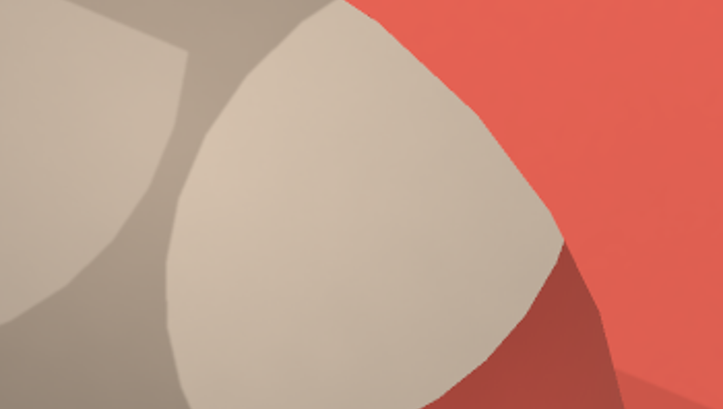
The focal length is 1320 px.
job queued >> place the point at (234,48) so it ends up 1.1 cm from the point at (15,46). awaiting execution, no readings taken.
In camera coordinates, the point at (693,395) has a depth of 7.1 cm.
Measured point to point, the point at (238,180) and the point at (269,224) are 0.5 cm apart.
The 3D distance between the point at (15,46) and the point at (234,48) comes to 1.9 cm.
